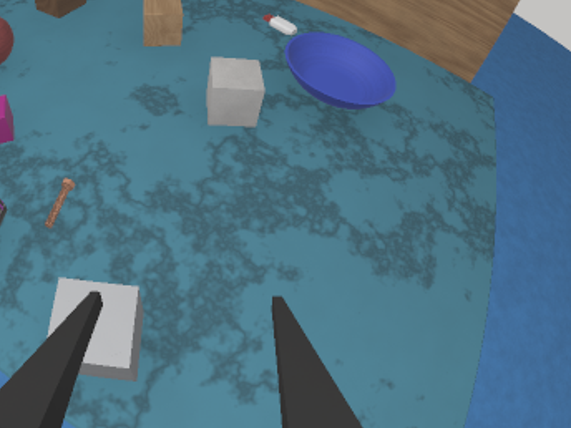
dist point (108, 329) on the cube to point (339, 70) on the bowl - 0.35 meters.
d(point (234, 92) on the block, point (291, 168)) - 0.08 meters.
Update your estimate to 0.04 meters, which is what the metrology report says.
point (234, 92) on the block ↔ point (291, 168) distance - 0.04 meters.
